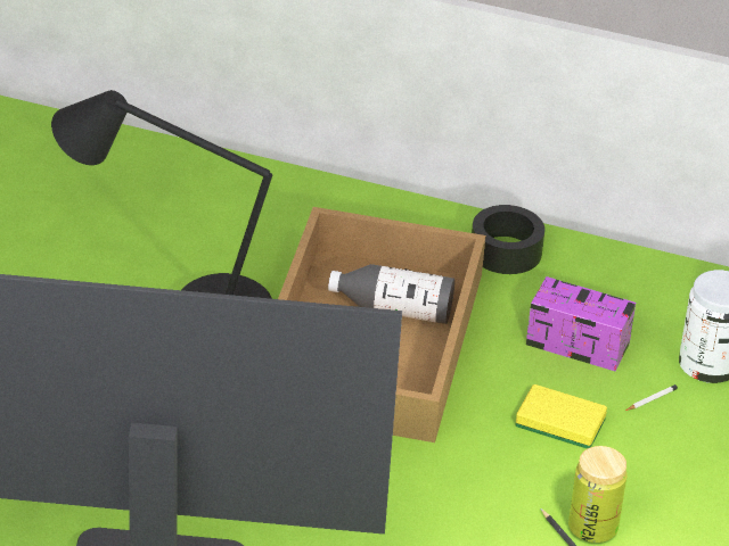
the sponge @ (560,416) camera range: 11 feet
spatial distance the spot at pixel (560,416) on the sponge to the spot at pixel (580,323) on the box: 0.5 feet
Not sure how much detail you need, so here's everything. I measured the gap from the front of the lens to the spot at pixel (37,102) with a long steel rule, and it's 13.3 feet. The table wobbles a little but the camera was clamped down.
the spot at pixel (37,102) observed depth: 13.3 feet
